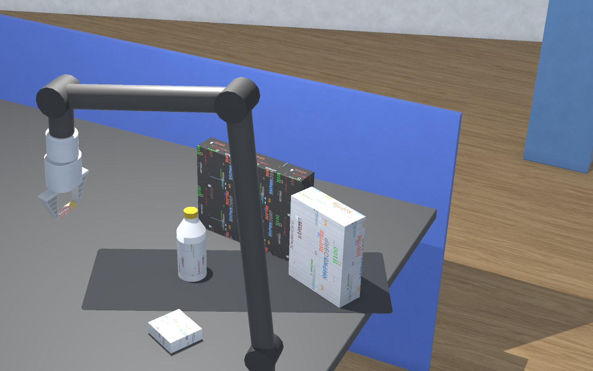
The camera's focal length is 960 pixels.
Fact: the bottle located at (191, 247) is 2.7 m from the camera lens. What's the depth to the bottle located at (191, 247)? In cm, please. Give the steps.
Depth ≈ 270.0 cm (as stated)
No estimate is needed, so the answer is 270.0 cm.
